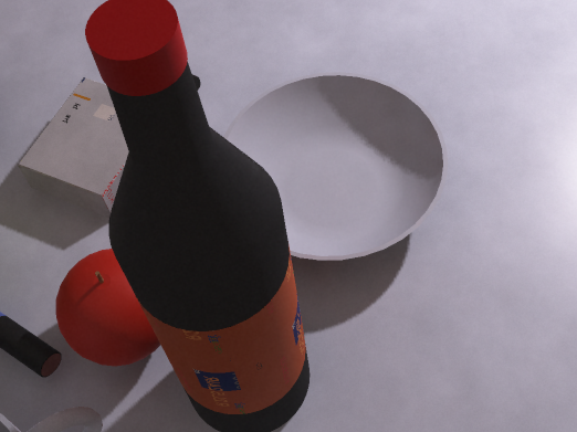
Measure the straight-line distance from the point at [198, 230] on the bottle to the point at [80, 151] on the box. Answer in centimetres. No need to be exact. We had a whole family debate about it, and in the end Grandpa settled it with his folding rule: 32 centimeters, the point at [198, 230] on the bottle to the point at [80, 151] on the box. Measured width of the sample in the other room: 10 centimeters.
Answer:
32 centimeters
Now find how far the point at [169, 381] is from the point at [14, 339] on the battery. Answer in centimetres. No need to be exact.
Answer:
11 centimeters
